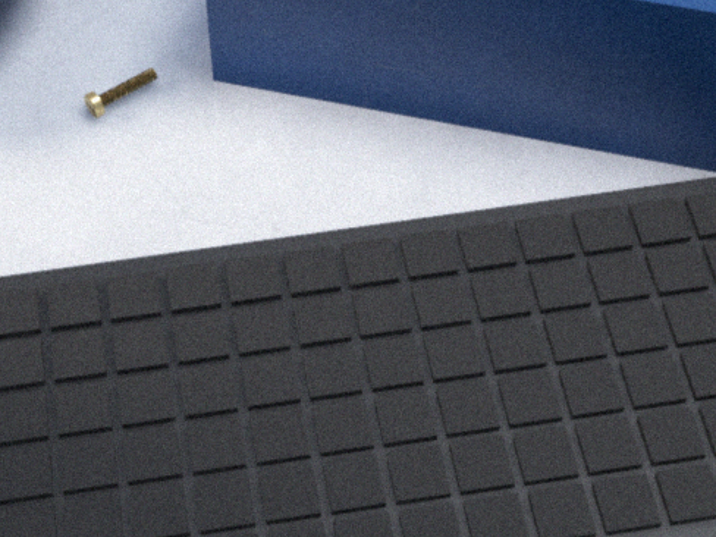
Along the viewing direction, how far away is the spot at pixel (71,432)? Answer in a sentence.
The camera is separated from the spot at pixel (71,432) by 0.46 metres.
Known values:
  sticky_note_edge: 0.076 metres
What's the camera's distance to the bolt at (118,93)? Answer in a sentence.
The camera sees the bolt at (118,93) at a depth of 0.549 metres.
